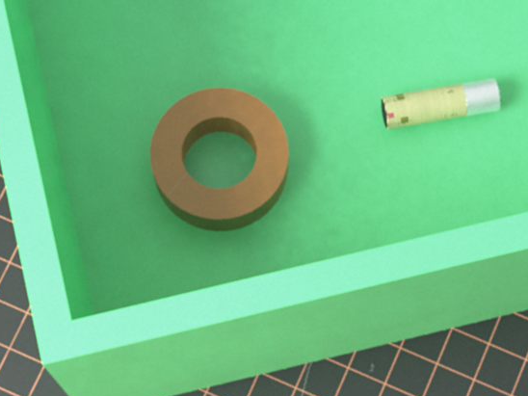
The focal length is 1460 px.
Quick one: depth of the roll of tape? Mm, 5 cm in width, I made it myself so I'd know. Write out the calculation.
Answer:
Real size = 5.0 cm, as given
Edge pixels: (150, 159), (287, 159)
Size in the image = 287 − 150 = 137 px
Distance from the camera = focal length × real size ÷ size in the image = 1460 × 5.0 ÷ 137 = 53.3 cm
